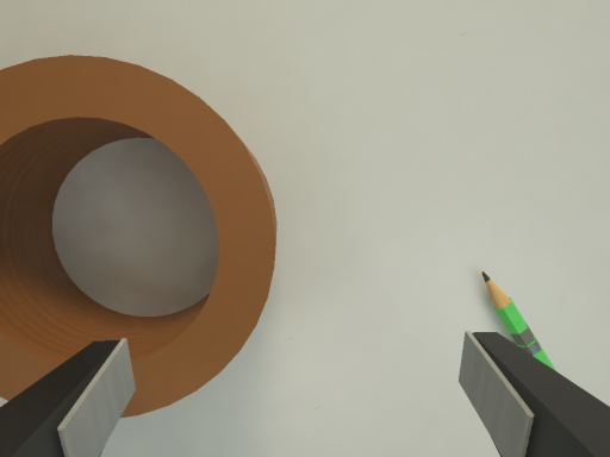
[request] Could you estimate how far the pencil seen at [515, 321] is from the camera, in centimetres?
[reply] 17 cm
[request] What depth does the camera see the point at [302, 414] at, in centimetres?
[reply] 17.7 cm
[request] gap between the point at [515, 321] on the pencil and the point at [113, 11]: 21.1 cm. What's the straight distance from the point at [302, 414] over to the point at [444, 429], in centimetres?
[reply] 6.8 cm
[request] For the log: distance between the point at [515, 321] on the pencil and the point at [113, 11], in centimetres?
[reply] 21.1 cm
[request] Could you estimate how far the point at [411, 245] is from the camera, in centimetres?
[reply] 17.2 cm
